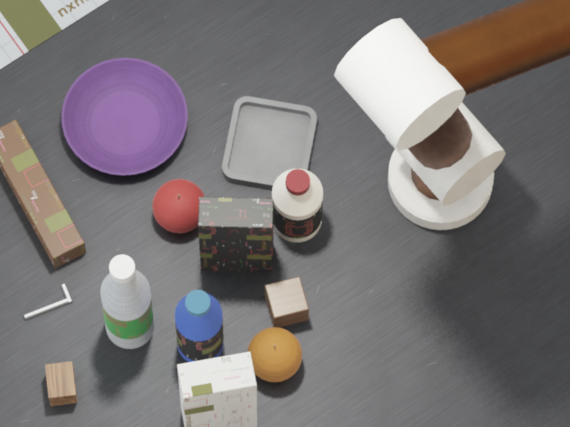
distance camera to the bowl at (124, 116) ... 13ft
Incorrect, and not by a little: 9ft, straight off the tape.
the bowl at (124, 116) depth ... 9ft
